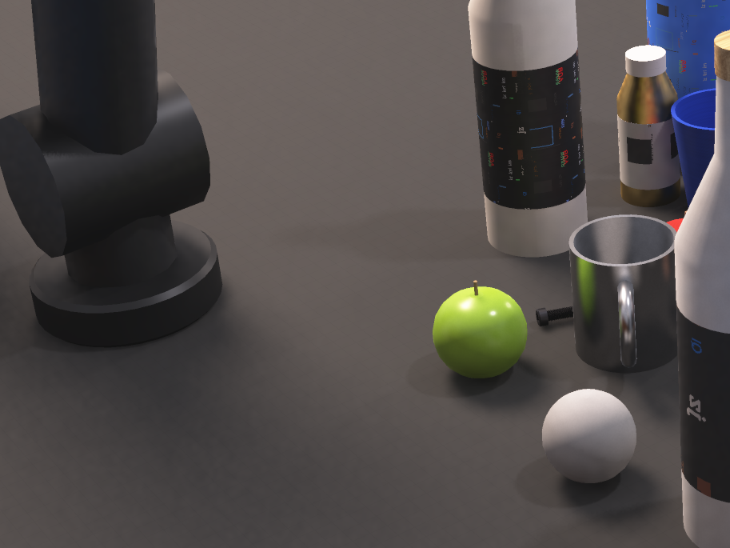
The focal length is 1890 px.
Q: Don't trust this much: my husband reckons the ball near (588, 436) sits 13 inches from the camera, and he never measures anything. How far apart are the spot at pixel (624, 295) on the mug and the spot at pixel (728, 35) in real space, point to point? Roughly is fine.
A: 11 inches
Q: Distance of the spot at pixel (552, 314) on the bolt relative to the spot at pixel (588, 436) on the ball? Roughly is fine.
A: 8 inches
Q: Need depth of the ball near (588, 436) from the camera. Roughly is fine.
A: 44 inches
